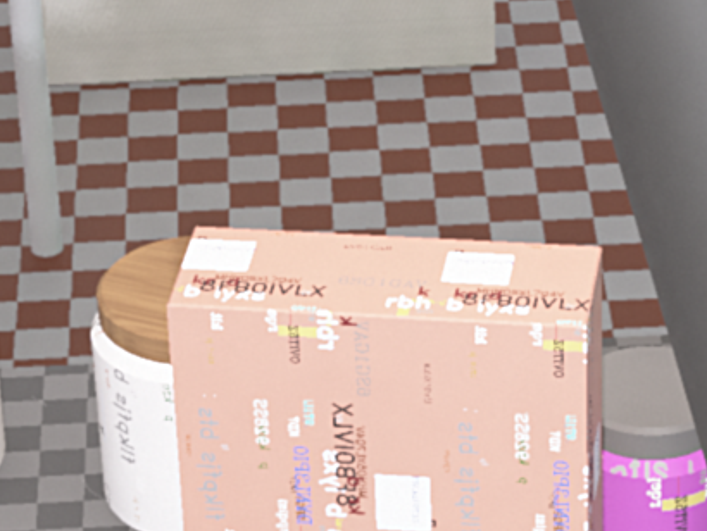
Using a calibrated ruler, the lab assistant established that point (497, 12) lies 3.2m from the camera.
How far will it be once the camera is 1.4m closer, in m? 1.8m
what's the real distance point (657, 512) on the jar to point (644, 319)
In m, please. approx. 1.58m
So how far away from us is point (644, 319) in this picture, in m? approx. 2.8m
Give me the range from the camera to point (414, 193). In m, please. approx. 2.96m
